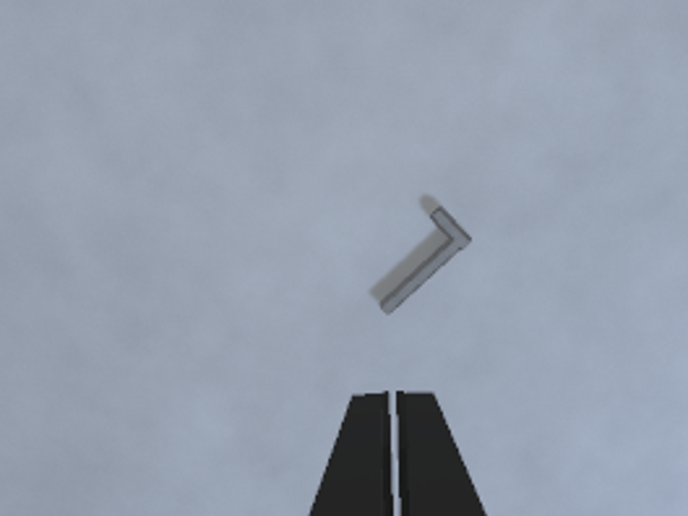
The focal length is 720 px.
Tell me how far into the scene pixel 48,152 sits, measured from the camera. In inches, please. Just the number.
12.8
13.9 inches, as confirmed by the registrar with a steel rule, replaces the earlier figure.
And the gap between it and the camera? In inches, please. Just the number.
13.9
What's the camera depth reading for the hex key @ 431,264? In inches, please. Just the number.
13.7
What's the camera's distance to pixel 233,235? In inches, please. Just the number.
14.1
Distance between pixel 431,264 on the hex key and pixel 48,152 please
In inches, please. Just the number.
7.4
